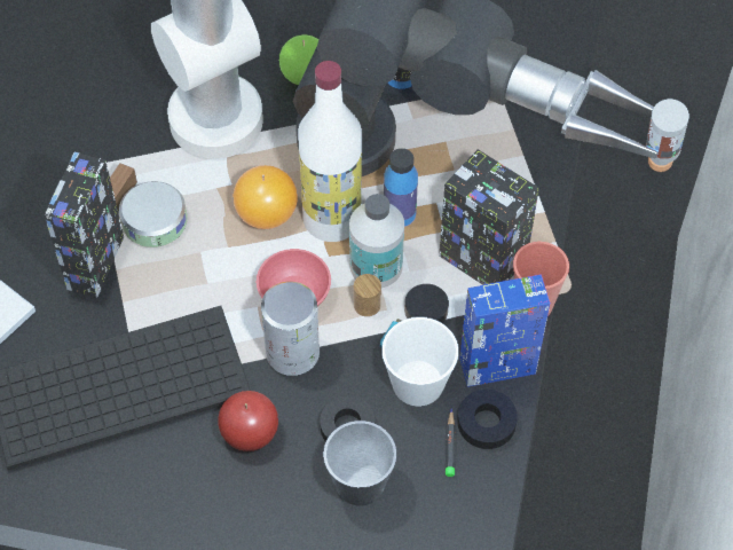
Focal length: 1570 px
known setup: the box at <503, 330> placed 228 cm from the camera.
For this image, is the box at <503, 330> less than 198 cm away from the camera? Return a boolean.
false

